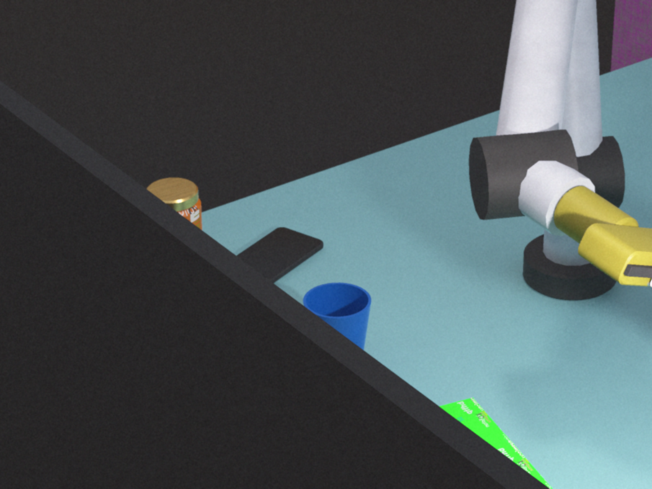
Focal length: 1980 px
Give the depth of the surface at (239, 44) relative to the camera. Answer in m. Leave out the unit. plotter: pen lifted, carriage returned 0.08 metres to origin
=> 4.81
